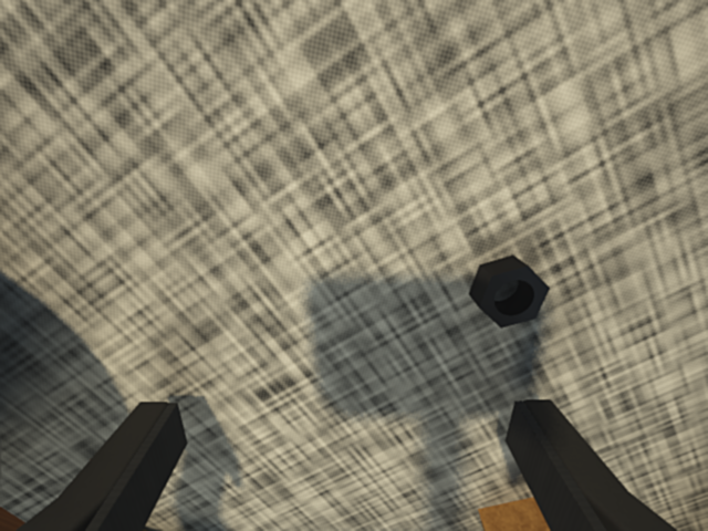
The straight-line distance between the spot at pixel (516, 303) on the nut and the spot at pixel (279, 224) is 7 cm.
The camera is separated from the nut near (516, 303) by 9 cm.
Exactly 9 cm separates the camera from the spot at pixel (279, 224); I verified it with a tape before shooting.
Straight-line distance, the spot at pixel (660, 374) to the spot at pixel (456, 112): 11 cm.
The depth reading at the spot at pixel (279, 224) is 9 cm.
